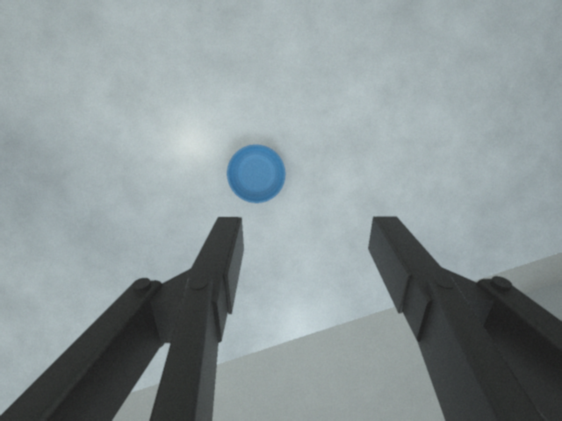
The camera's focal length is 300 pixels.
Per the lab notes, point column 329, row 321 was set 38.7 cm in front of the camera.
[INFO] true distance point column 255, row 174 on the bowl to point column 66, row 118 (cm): 21.4
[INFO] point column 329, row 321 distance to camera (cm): 38.7
